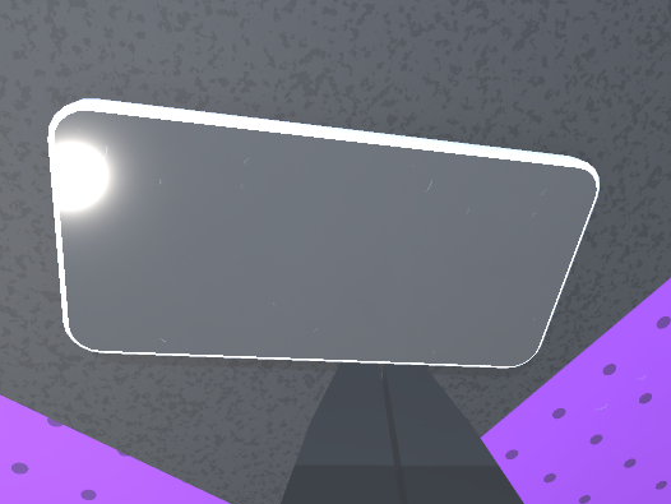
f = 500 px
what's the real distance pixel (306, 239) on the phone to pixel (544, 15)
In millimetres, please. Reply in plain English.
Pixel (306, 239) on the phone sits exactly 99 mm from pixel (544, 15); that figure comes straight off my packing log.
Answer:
Straight line: 99 mm.
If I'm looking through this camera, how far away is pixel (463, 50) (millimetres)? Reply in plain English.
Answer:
It's 154 mm away.
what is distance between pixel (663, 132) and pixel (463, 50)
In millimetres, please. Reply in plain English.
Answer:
I get 80 mm.
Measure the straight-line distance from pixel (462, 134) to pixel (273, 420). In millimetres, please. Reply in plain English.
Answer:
I get 132 mm.
